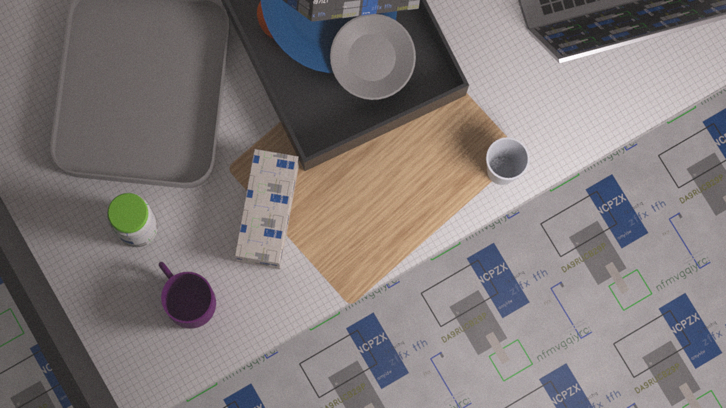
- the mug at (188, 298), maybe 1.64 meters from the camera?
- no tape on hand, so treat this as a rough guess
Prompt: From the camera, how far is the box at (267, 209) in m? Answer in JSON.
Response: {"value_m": 2.9}

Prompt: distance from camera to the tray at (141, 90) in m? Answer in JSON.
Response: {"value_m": 3}

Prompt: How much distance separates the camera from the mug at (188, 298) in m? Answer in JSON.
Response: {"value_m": 2.94}

